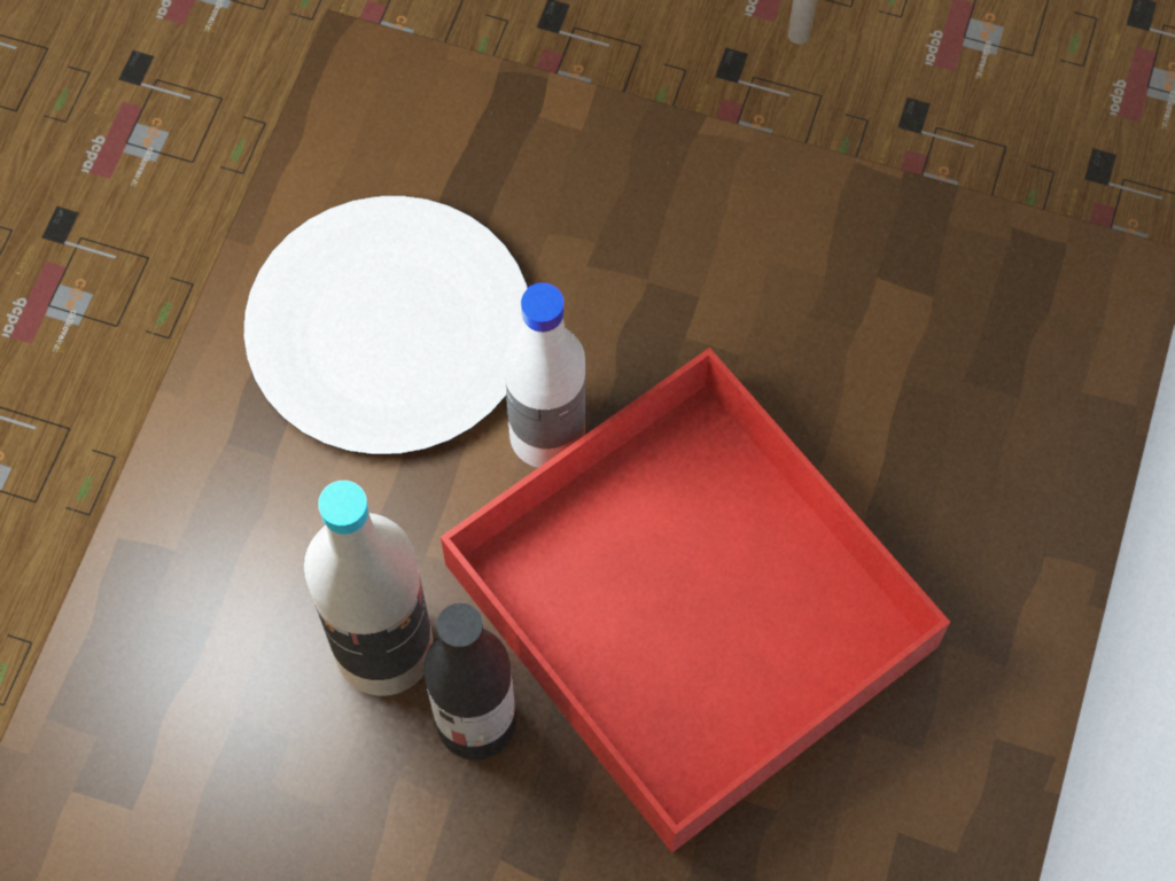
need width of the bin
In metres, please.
0.27
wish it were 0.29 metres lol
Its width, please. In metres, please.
0.27
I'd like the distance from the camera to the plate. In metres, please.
1.72
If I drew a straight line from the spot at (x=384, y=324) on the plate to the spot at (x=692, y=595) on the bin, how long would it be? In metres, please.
0.34
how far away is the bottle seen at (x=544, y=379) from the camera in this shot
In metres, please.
1.54
